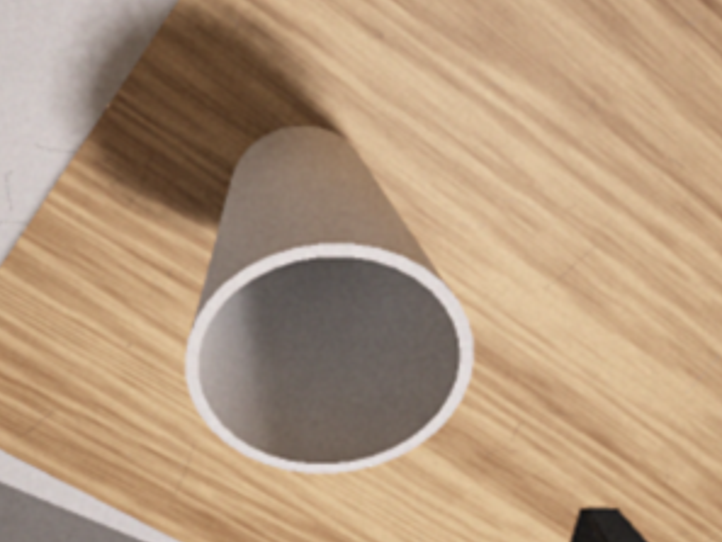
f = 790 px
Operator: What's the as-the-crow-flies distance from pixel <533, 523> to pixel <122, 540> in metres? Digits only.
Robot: 1.36
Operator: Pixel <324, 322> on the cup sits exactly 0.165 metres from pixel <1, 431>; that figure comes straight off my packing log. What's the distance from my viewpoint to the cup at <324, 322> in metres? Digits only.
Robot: 0.257
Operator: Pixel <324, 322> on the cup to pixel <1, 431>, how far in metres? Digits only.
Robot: 0.165
